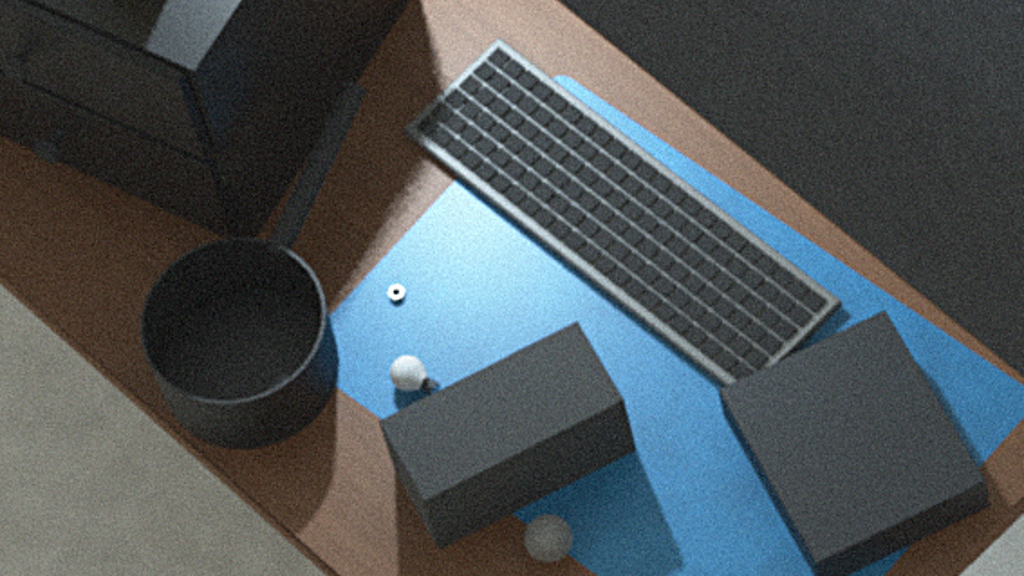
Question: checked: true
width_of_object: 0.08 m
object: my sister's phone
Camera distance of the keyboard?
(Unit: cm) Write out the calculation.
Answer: True size ≈ 13.0 cm
Endpoints: (580, 272), (663, 165)
Apparent size = √((663 - 580)² + (272 - 165)²) = 135 px
Focal length ≈ 6070 px
Depth = focal length · true size / apparent size = 6070 · 13.0 / 135 = 584.5 cm
